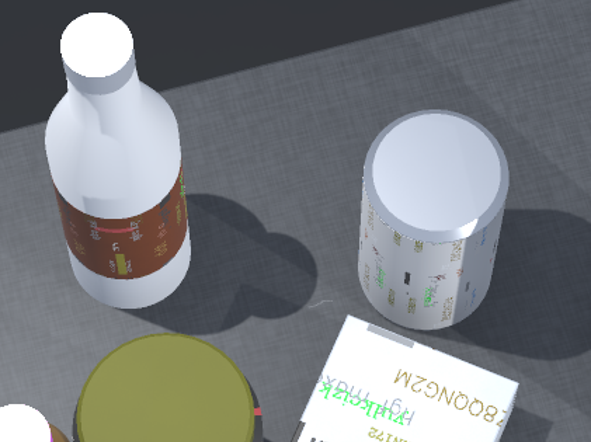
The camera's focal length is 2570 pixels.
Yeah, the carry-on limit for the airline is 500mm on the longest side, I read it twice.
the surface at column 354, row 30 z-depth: 2154mm.
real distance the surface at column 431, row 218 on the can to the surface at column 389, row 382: 98mm.
